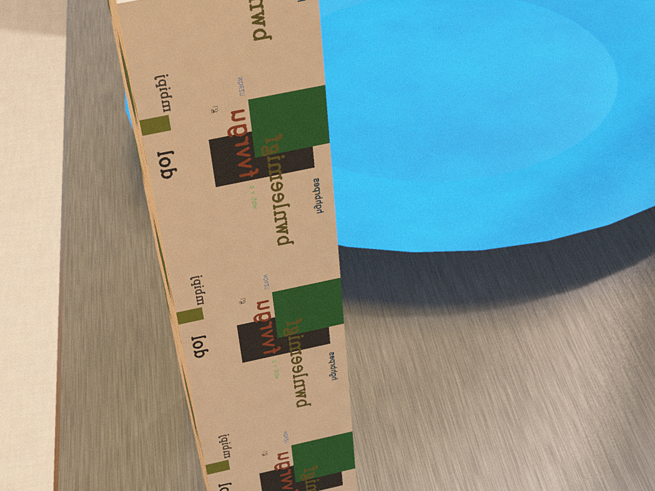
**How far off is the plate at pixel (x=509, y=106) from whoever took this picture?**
about 517 millimeters

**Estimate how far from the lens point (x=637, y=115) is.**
about 499 millimeters

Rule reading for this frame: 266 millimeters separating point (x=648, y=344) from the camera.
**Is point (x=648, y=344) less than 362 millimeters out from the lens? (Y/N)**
Y

